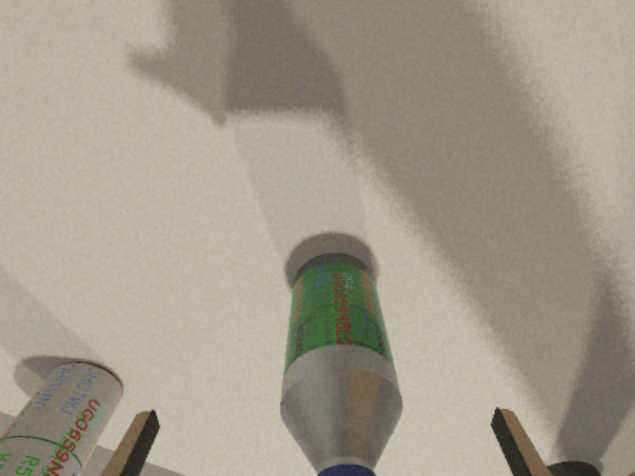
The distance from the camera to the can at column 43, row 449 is 10.8 inches.
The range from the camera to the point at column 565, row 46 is 8.8 inches.
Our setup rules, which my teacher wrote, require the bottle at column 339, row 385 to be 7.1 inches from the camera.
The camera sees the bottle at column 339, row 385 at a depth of 7.3 inches.
